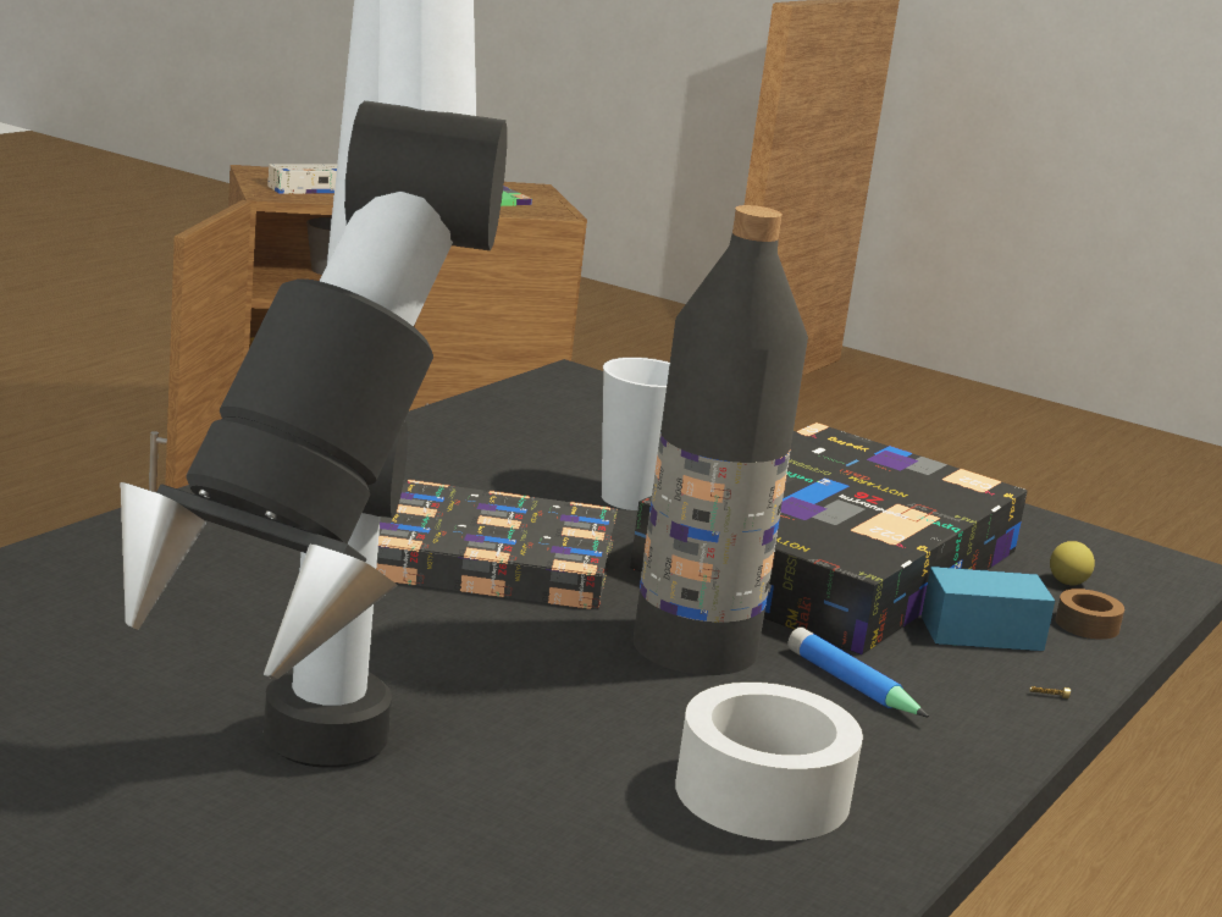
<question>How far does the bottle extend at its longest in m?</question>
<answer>About 0.3 metres.</answer>
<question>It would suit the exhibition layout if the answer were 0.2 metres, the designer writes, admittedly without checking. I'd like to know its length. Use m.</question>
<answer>About 0.3 metres.</answer>
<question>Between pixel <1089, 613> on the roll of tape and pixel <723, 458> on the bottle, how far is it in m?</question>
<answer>About 0.4 metres.</answer>
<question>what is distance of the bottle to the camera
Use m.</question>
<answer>About 1.3 metres.</answer>
